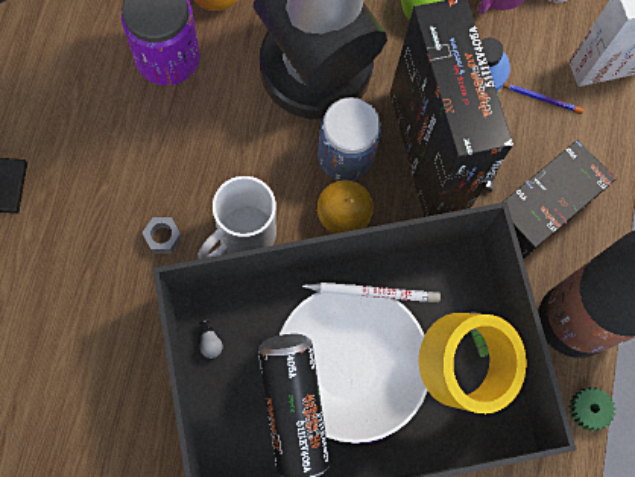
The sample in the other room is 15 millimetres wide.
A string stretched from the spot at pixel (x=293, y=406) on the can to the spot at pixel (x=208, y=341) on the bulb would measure 181 millimetres.
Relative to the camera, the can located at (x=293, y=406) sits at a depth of 873 millimetres.
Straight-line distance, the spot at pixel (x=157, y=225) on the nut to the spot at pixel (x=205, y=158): 104 millimetres.
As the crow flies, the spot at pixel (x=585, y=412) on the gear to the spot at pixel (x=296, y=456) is 343 millimetres.
